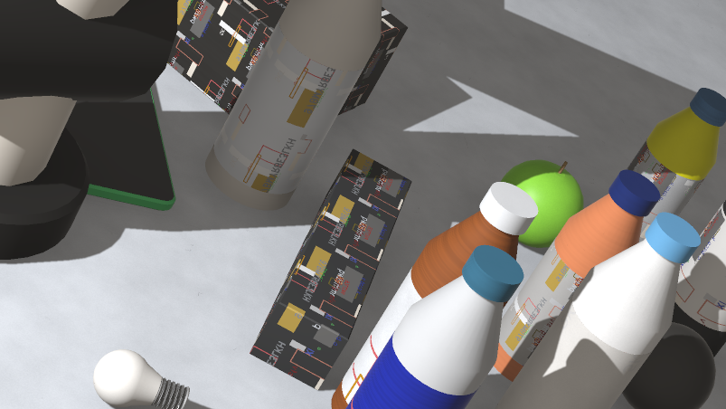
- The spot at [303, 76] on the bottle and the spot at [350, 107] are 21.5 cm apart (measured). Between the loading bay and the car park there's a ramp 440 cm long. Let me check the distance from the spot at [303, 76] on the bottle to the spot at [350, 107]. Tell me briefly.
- That's given as 21.5 cm.
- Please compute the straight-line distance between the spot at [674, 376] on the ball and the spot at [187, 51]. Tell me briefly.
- It comes to 41.1 cm.
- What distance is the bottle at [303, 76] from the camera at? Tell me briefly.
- The camera is 113.7 cm from the bottle at [303, 76].
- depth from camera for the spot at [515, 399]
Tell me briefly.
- It's 109.9 cm away.
